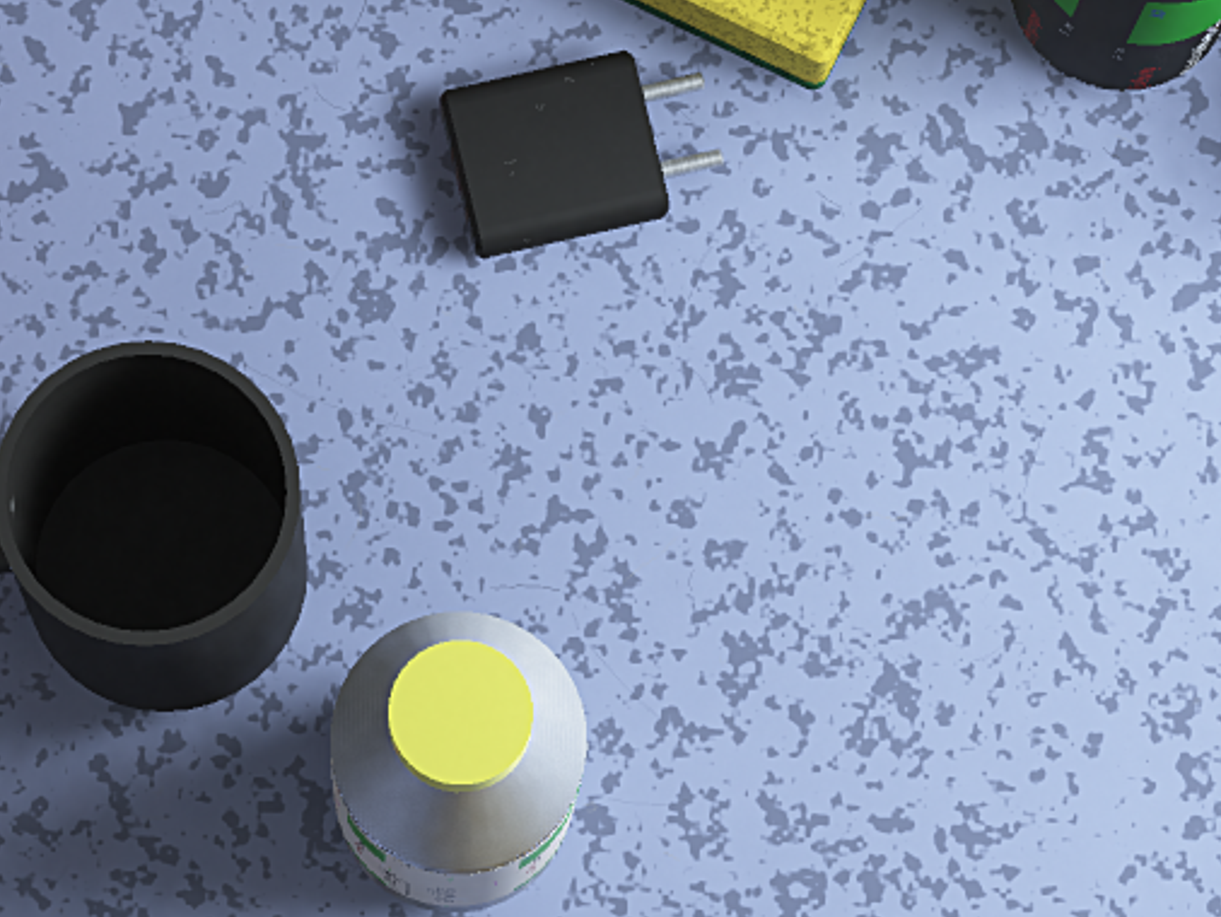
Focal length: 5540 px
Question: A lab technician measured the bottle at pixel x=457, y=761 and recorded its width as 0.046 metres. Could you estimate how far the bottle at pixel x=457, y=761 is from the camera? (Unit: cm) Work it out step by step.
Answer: Real size: about 4.6 cm (your figure)
Opposite edges: (331, 761), (582, 761)
Apparent size = 582 - 331 = 251 px
Depth = focal length * real size / apparent size = 5540 * 4.6 / 251 = 101.5 cm
